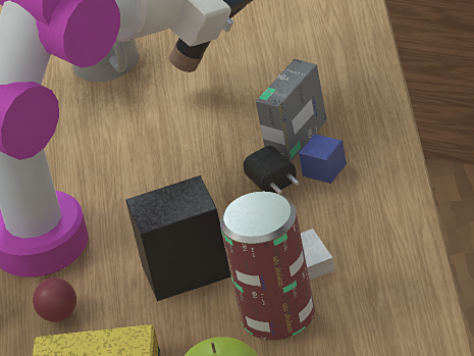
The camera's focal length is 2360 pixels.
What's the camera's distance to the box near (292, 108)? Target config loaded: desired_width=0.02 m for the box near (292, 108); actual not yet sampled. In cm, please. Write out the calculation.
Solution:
Actual span ≈ 8.1 cm
Opposite edges: (264, 141), (319, 79)
Span in the image = √((319 − 264)² + (141 − 79)²) = 83 px
Depth = focal length × actual span ÷ span in the image = 2360 × 8.1 ÷ 83 = 230.3 cm
